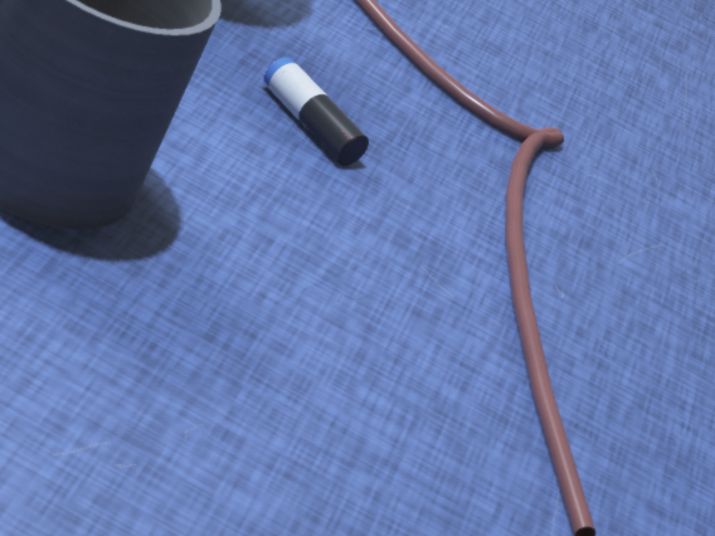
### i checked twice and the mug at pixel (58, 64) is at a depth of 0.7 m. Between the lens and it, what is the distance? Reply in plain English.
The depth is 0.7 m.

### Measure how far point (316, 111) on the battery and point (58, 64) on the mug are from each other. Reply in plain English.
0.174 m

